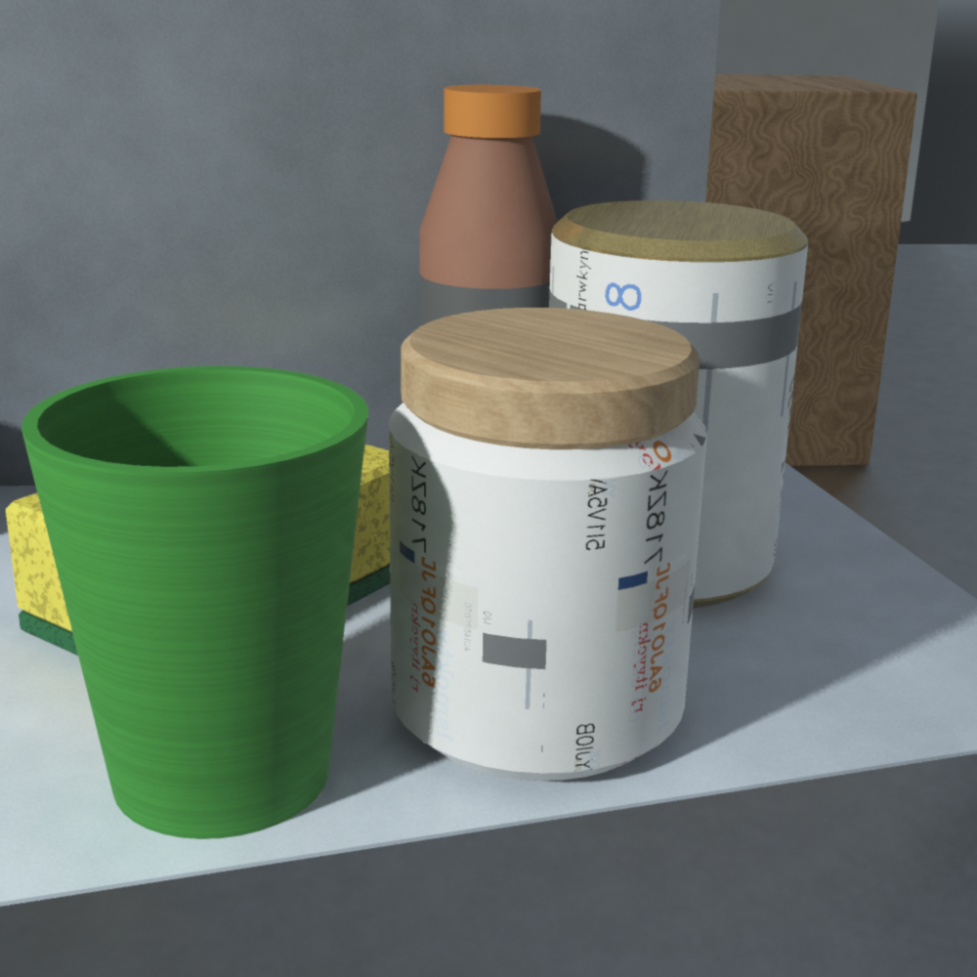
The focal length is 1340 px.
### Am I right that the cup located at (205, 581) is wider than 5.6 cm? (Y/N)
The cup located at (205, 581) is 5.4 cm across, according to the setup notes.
N.

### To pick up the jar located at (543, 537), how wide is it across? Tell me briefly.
6.5 cm wide.

